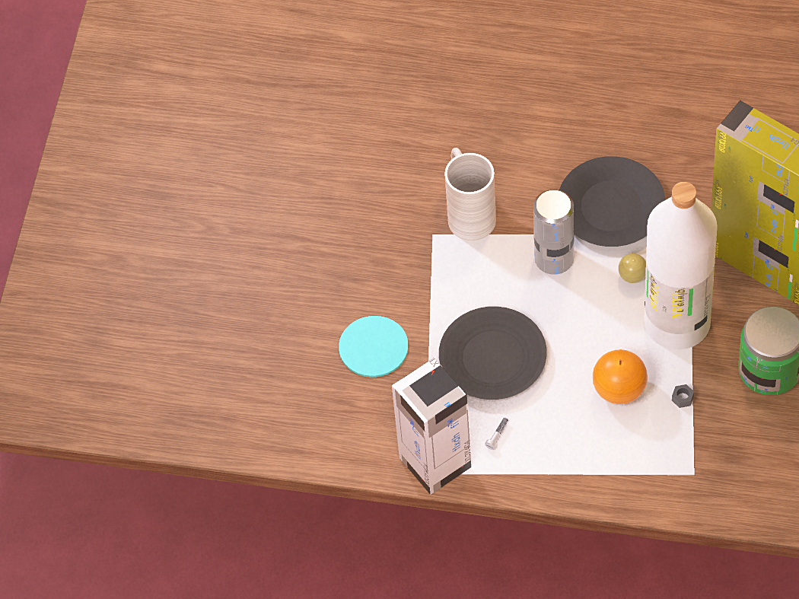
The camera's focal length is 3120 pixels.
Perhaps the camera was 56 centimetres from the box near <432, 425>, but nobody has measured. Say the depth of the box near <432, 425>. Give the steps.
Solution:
True size ≈ 9.5 cm
Edge pixels: (397, 429), (468, 422)
Size in pixels = √((468 - 397)² + (429 - 422)²) = 71 px
Distance from the camera = focal length × true size / size in pixels = 3120 × 9.5 / 71 = 417.5 cm
